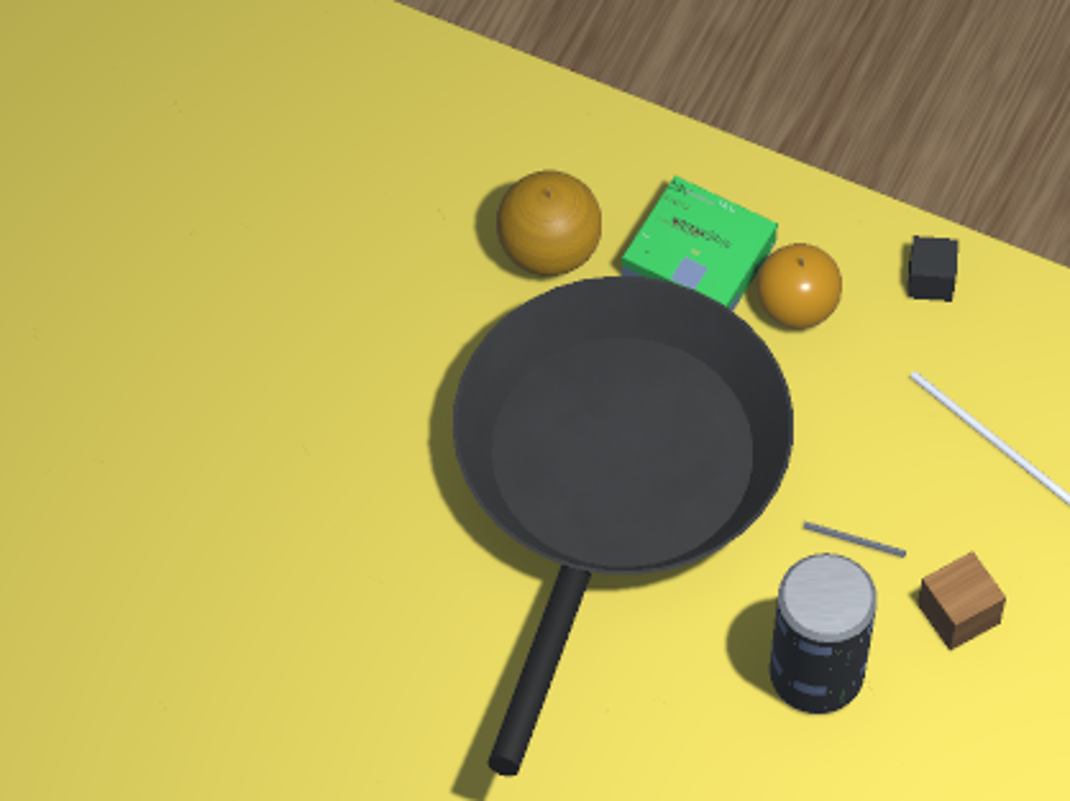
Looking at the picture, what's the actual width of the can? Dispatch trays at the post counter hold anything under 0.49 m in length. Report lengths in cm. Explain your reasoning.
Distance from the camera ≈ 256.8 cm
Edges: (773, 625), (869, 641)
Size in pixels = √((869 - 773)² + (641 - 625)²) = 97 px
Focal length ≈ 3870 px
Real size = distance from the camera · size in pixels / focal length = 256.8 · 97 / 3870 = 6.4 cm
